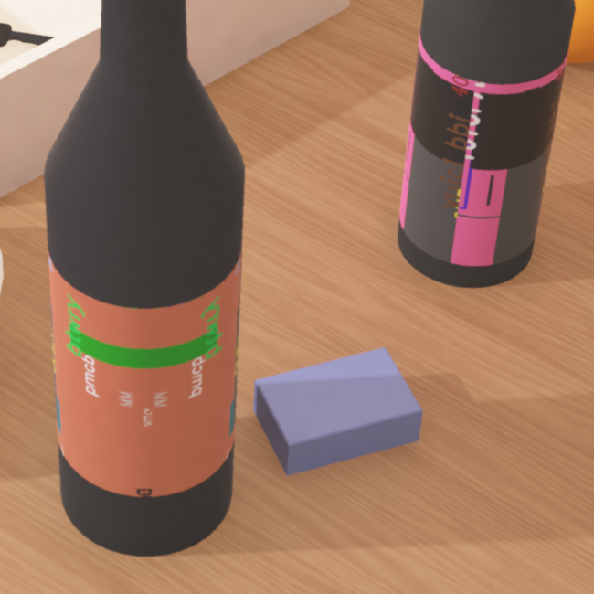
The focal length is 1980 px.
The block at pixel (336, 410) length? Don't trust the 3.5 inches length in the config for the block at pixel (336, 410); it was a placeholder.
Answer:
2.7 inches
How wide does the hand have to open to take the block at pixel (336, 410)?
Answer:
1.8 inches
